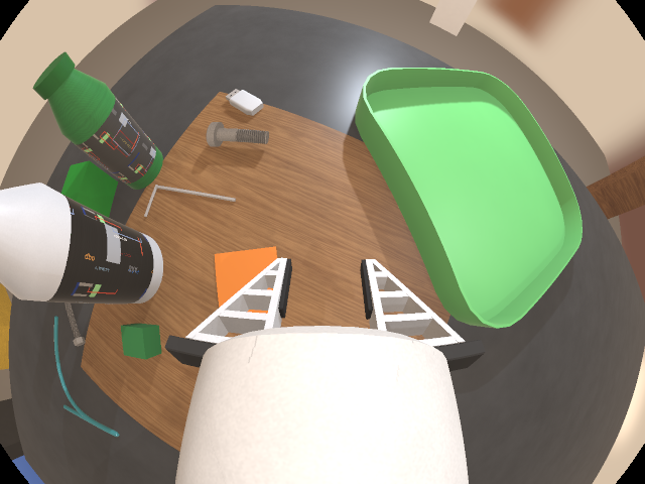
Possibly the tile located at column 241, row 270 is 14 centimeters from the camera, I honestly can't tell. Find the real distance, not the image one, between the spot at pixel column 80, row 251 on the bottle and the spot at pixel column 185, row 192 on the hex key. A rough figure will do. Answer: 11 centimeters
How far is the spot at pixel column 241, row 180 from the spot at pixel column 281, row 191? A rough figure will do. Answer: 4 centimeters
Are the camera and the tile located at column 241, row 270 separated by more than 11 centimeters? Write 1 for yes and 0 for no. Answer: 1
